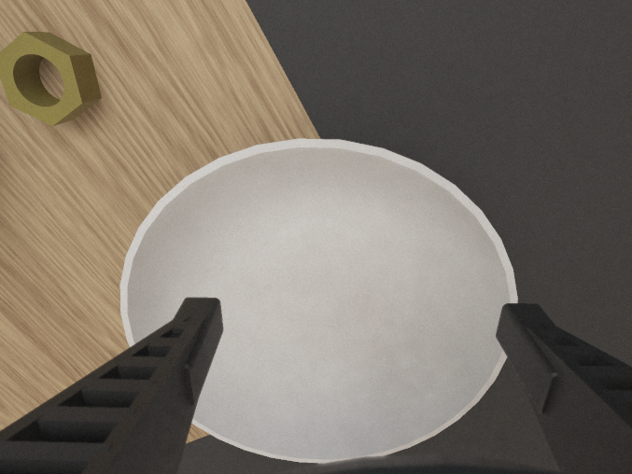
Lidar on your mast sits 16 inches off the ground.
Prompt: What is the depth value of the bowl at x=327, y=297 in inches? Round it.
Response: 9

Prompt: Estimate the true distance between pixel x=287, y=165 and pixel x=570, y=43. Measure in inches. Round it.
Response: 5

